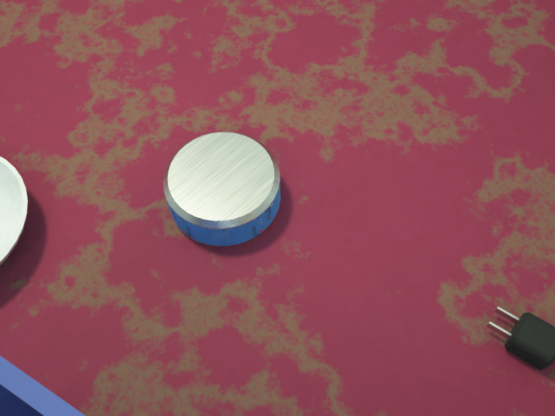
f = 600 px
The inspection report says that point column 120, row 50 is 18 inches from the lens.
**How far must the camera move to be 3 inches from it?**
15 inches

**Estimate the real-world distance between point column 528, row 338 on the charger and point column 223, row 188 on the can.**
7.4 inches

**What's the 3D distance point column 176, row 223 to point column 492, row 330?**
7.6 inches

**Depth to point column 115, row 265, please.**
14.3 inches

